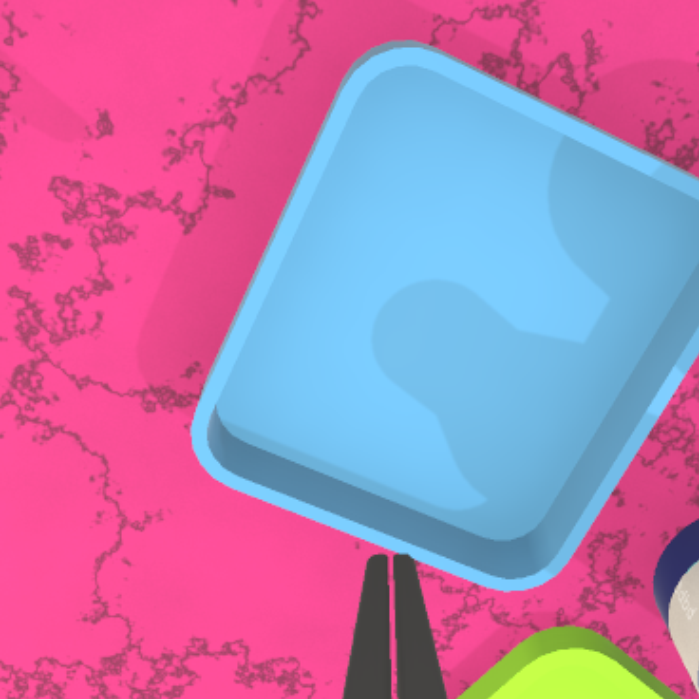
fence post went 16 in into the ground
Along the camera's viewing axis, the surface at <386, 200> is 10 in out.
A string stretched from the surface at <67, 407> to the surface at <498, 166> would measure 5 in.
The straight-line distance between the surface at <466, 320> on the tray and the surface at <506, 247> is 1 in.
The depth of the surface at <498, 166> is 9 in.
